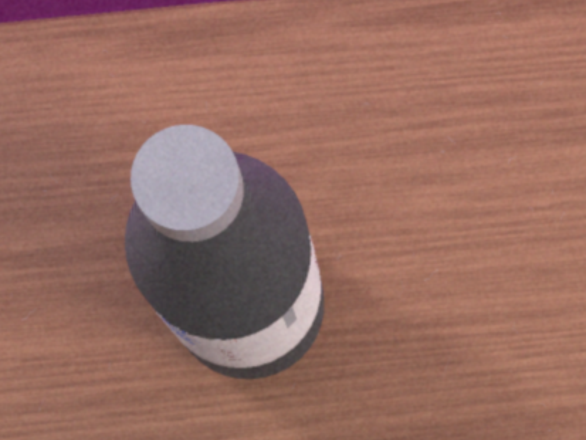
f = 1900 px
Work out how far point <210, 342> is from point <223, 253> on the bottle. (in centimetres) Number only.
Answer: 8.3
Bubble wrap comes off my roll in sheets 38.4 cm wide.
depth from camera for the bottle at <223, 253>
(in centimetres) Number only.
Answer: 56.8
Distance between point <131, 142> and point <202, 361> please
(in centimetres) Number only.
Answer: 9.8
